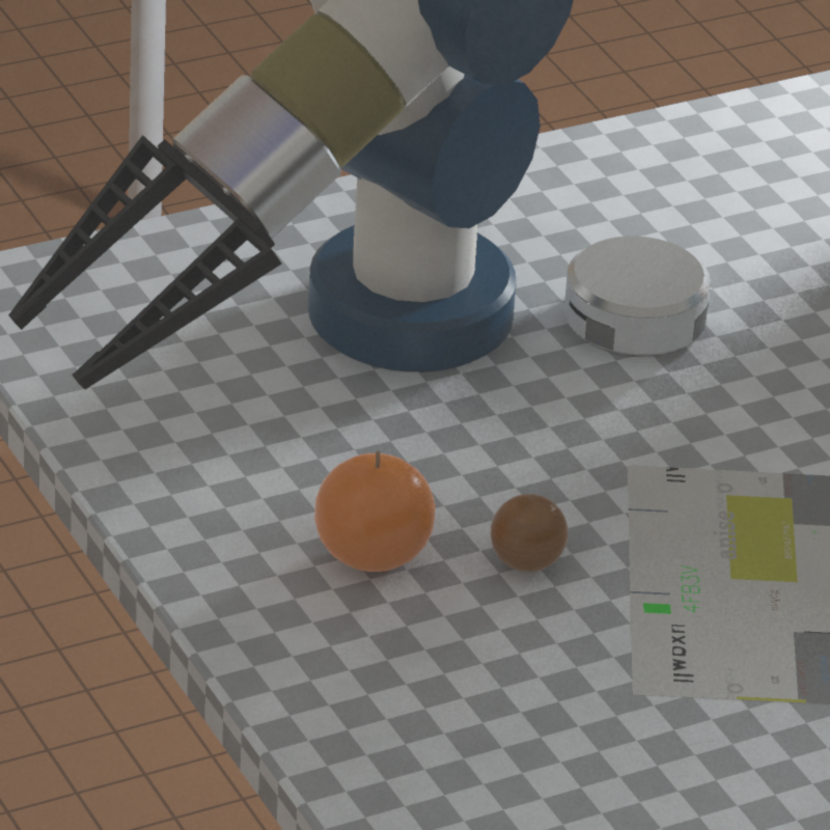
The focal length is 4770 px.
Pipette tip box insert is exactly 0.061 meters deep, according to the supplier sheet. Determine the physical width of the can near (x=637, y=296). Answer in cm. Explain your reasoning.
Distance ≈ 279.9 cm
Edges: (565, 289), (707, 303)
Size in the image = √((707 - 565)² + (303 - 289)²) = 143 px
Actual size = distance × size in the image / focal length = 279.9 × 143 / 4770 = 8.4 cm
